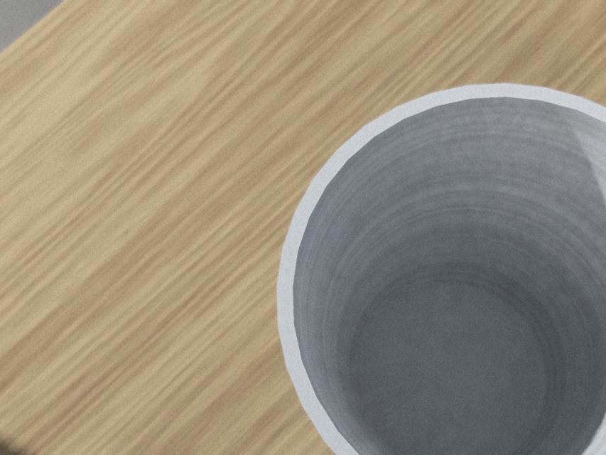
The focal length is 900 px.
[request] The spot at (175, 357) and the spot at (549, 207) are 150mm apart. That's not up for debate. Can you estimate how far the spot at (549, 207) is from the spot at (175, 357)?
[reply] 150mm
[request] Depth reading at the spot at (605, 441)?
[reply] 244mm
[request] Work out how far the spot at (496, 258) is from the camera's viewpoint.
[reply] 307mm
